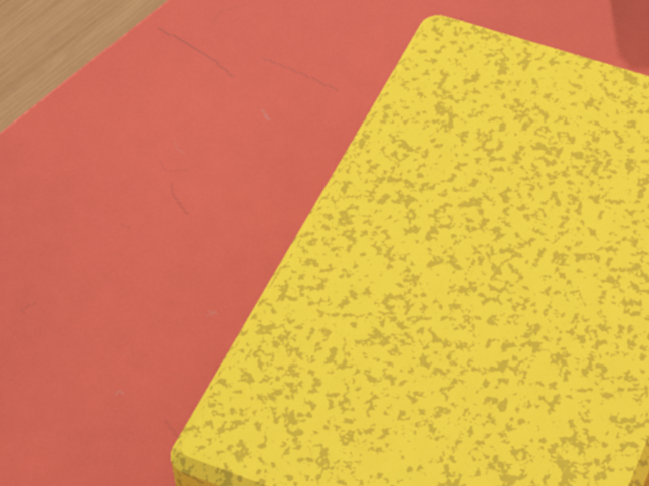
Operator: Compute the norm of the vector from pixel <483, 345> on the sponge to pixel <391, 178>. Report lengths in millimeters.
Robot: Around 41 mm
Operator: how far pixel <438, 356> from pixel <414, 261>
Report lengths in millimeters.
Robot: Around 21 mm
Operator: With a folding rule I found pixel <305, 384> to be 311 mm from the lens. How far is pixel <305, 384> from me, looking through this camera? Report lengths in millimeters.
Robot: 311 mm
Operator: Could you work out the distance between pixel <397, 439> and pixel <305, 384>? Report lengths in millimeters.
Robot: Around 18 mm
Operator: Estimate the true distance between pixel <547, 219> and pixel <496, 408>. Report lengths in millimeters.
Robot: Around 40 mm
